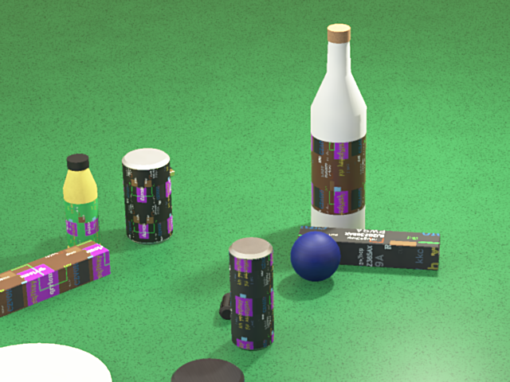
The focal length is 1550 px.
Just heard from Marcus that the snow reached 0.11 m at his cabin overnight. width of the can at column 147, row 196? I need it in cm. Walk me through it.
Distance ≈ 214.6 cm
Opposite edges: (124, 198), (171, 195)
Span in the image = √((171 - 124)² + (198 - 195)²) = 47 px
Physical span = distance · span in the image / focal length = 214.6 · 47 / 1550 = 6.5 cm
